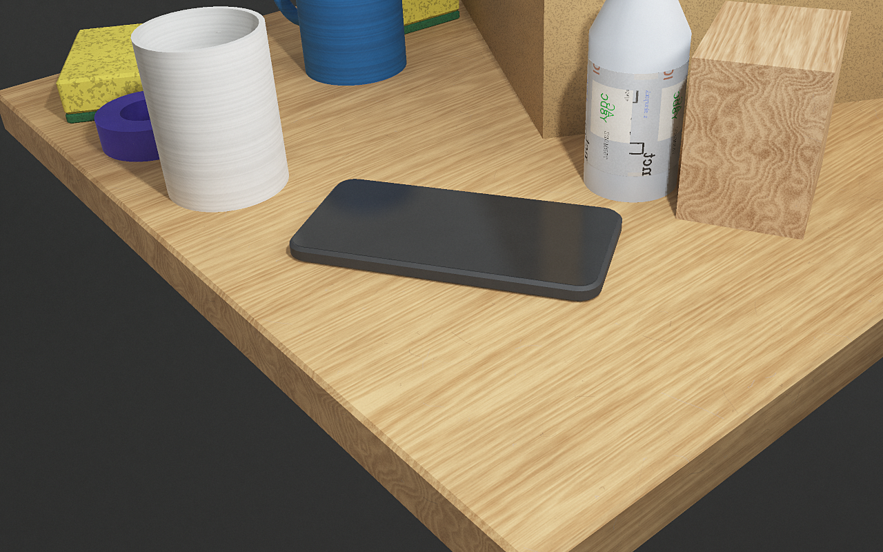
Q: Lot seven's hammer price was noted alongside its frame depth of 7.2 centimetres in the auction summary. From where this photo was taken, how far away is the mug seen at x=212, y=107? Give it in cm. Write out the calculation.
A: Physical span ~ 10.9 cm
Edges: (194, 8), (228, 210)
Apparent span = sqrt((228 - 194)**2 + (210 - 8)**2) = 205 px
Focal length ~ 950 px
Depth = focal length * physical span / apparent span = 950 * 10.9 / 205 = 50.5 cm
